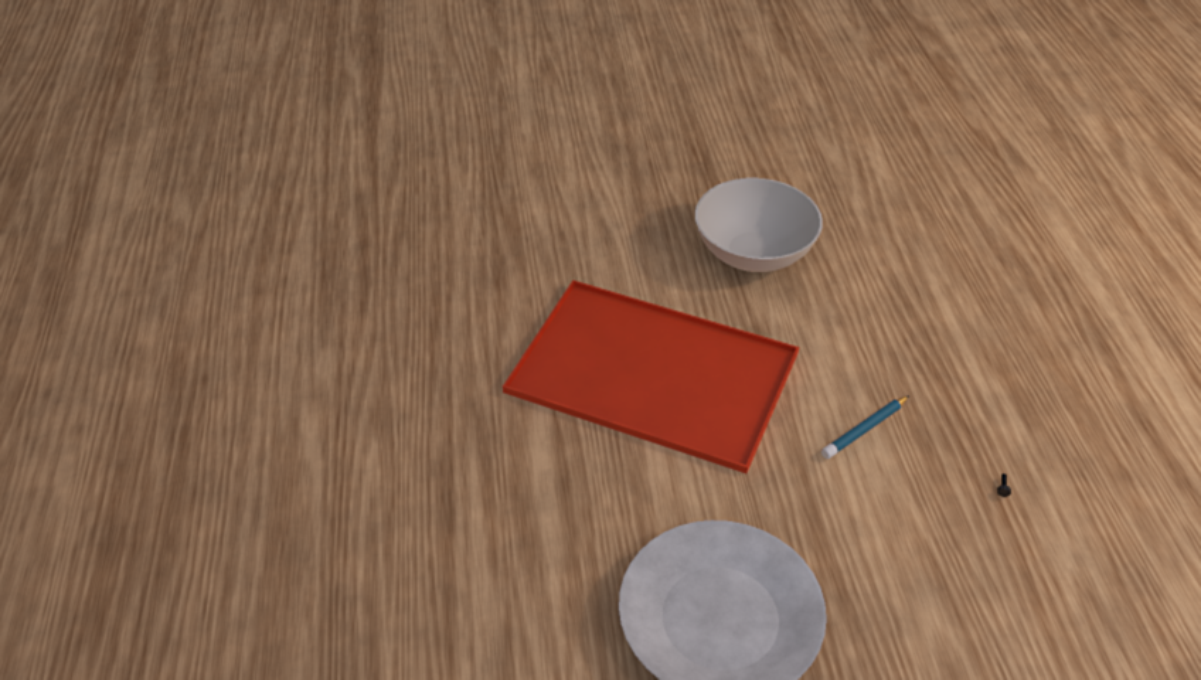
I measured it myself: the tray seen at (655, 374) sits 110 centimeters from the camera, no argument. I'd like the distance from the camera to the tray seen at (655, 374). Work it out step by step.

Distance ~ 110.0 cm (given)
No estimate is needed, so the answer is 110.0 cm.
